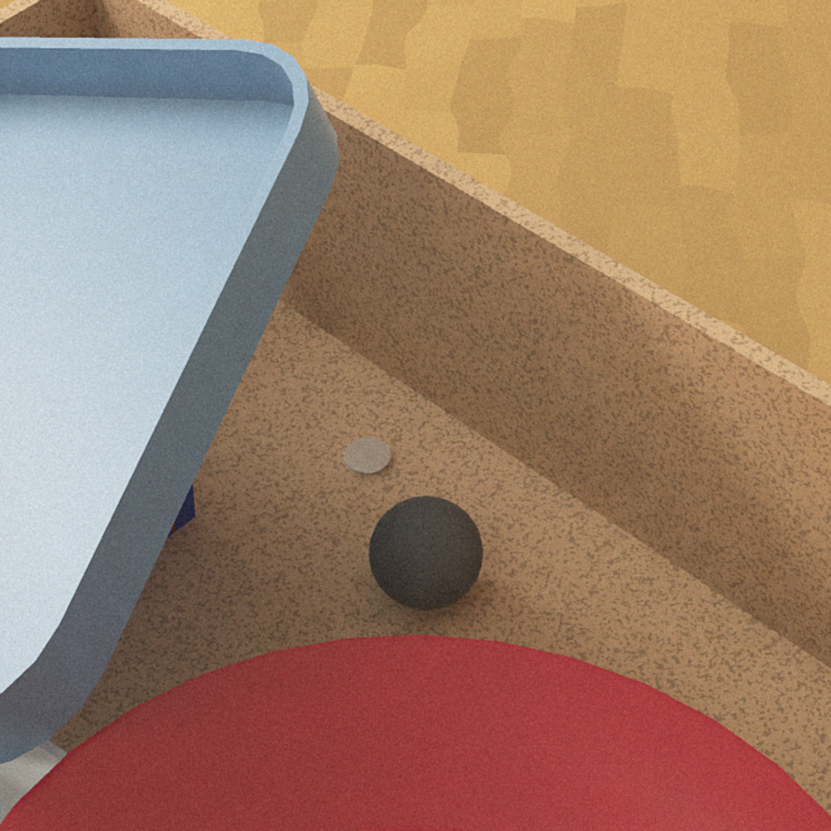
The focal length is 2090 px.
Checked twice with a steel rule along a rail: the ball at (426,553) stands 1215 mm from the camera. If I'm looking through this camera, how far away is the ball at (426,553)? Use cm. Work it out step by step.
Distance from the camera ≈ 121.5 cm, as given
There's nothing to calculate: the depth is 121.5 cm.
